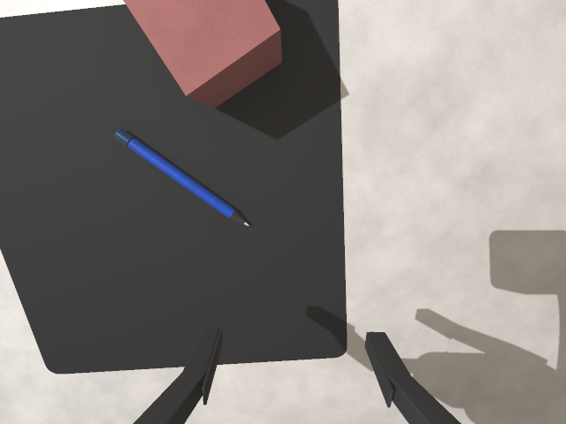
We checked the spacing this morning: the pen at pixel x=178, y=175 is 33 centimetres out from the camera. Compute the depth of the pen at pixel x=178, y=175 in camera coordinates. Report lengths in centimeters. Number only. 33
